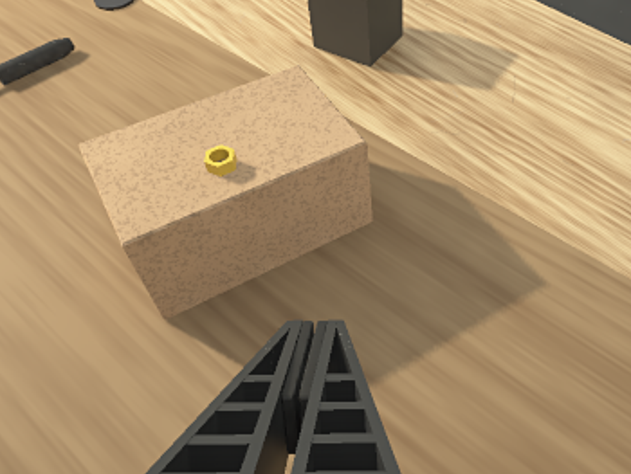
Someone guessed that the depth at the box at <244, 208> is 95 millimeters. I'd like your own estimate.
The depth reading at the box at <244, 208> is 221 millimeters.
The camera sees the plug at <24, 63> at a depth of 346 millimeters.
